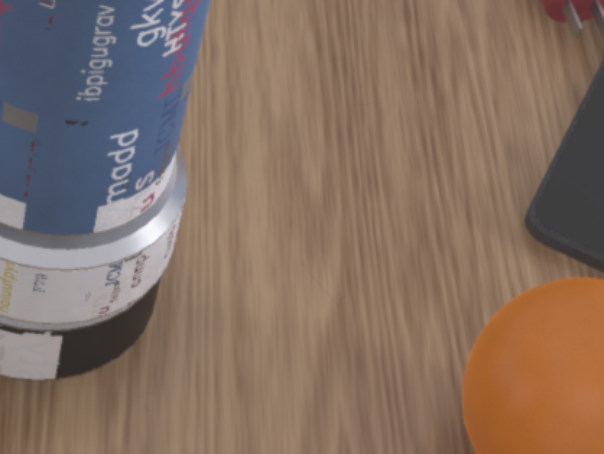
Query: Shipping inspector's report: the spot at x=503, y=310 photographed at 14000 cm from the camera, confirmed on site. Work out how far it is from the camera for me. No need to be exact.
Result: About 56 cm, going by the photo. Is 14000 cm a typo?
